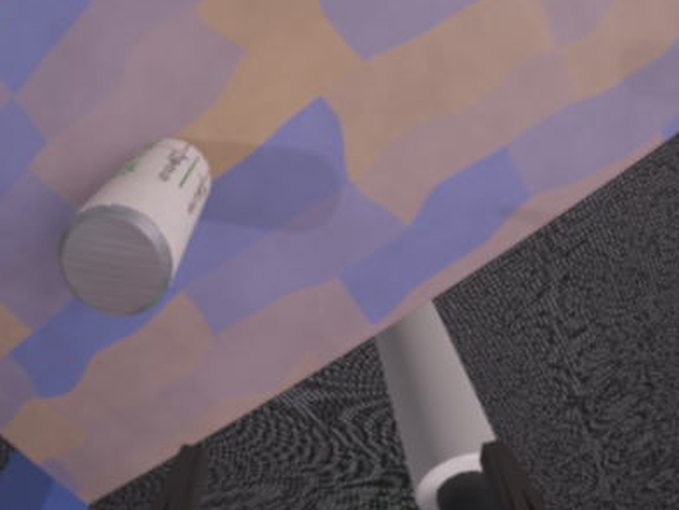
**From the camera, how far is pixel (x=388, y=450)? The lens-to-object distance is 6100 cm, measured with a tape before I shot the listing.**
6100 cm can't be right. It looks like about 168.5 cm.

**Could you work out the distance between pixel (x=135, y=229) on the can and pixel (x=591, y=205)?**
roughly 141.6 cm

